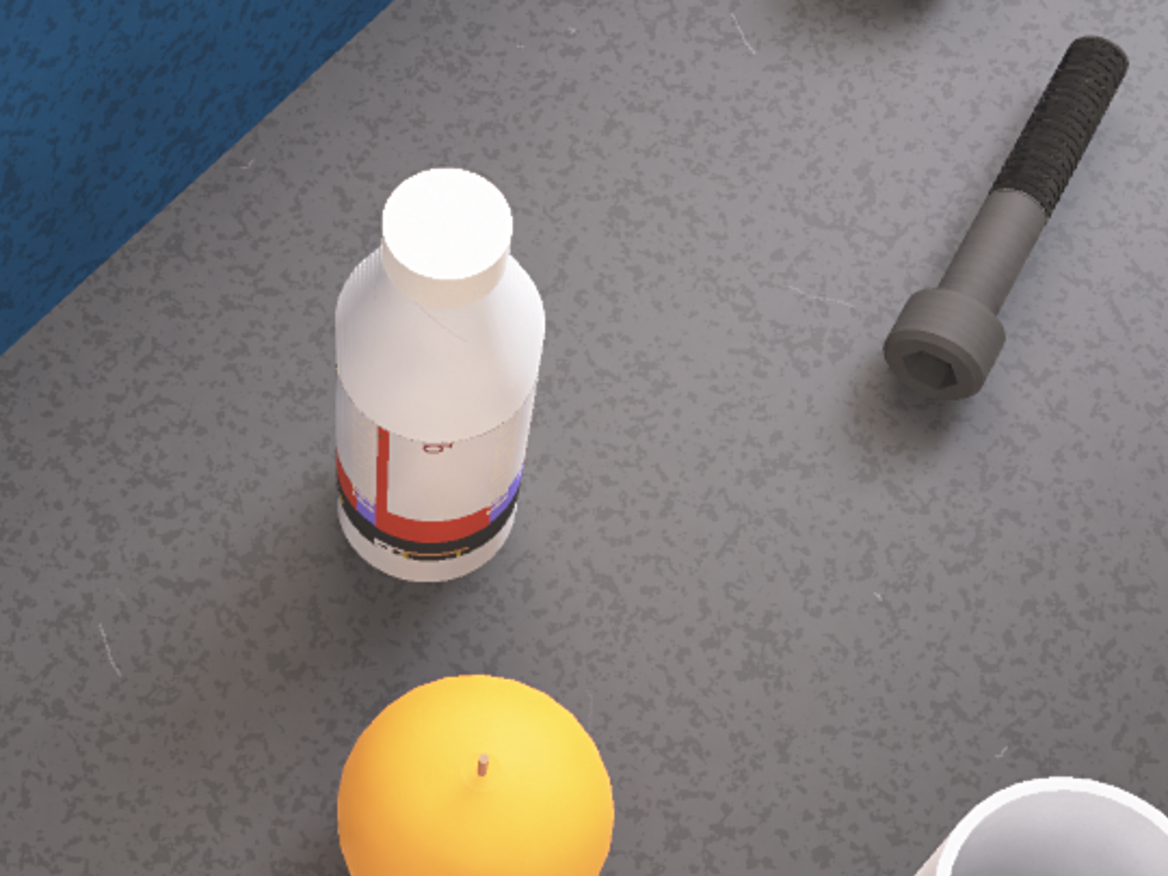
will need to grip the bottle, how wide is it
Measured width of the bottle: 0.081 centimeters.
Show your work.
0.081 centimeters can't be right, so I'll go by the picture.
Depth ~ 54.6 cm
Opposite edges: (336, 375), (537, 375)
Apparent size = 537 - 336 = 201 px
Focal length ~ 2190 px
Actual size = depth * apparent size / focal length = 54.6 * 201 / 2190 = 5.0 cm
